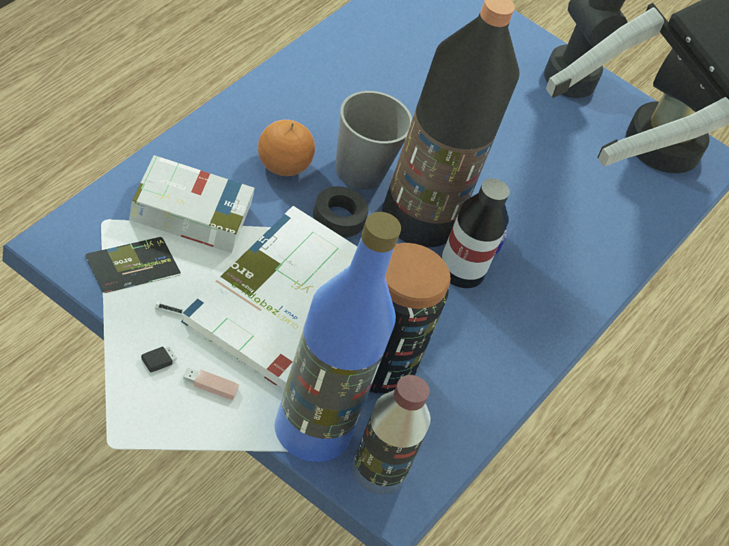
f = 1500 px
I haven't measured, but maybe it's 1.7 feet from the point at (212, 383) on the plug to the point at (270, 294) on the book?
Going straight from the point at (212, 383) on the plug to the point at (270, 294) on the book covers 0.4 feet.
